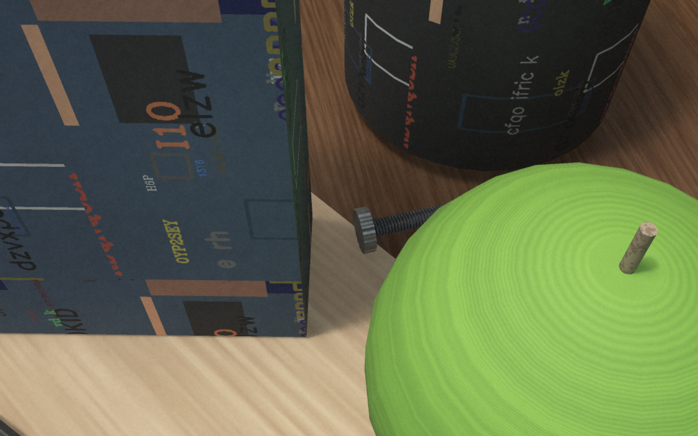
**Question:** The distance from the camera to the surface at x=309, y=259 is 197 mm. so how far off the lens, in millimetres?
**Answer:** 197

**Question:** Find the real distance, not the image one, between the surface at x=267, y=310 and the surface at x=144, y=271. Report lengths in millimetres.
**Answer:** 30

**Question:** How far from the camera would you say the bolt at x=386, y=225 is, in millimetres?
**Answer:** 199

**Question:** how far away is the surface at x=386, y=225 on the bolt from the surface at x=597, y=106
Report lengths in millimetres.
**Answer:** 67

